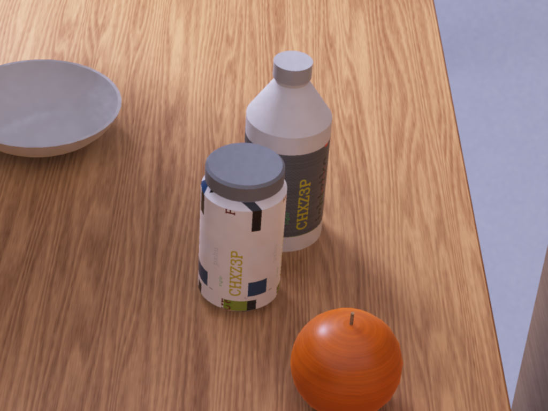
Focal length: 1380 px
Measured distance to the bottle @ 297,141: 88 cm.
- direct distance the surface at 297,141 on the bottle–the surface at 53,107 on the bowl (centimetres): 25.6
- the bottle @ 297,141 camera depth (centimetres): 88
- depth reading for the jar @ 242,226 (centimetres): 83.4
